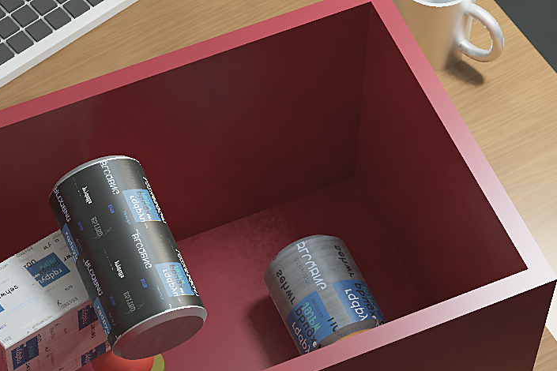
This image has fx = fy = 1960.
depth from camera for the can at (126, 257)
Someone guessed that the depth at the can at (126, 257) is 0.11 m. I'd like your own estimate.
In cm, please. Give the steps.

Actual span ≈ 13.3 cm
Opposite edges: (87, 163), (167, 350)
Apparent span = √((167 - 87)² + (350 - 163)²) = 203 px
Distance from the camera = focal length × actual span / apparent span = 1960 × 13.3 / 203 = 128.4 cm
